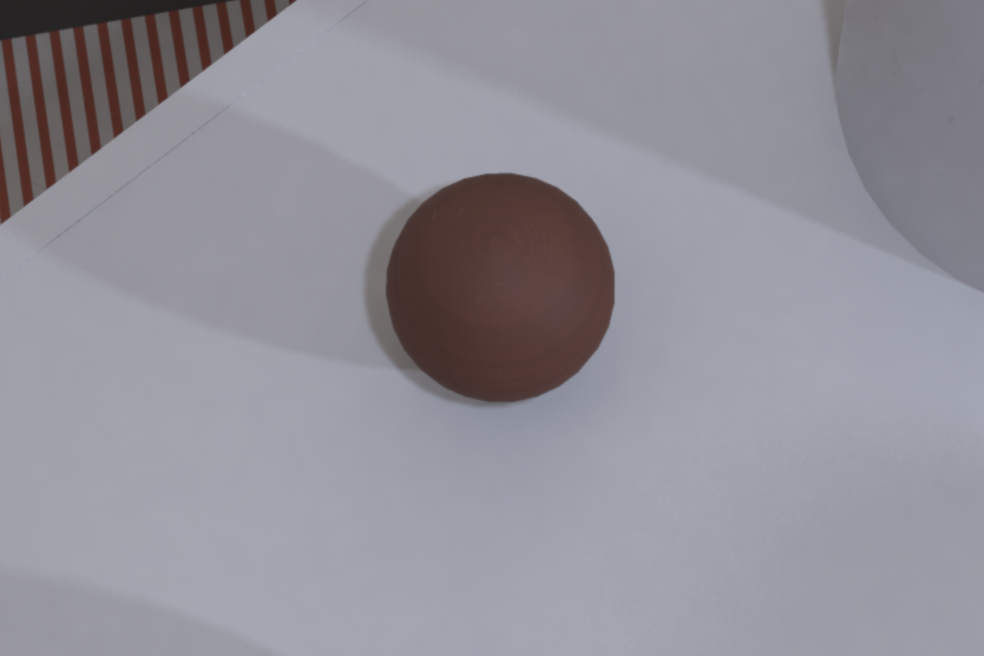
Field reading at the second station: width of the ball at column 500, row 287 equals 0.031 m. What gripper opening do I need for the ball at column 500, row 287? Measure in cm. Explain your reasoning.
Real span = 3.1 cm (given)
No estimate is needed, so the answer is 3.1 cm.
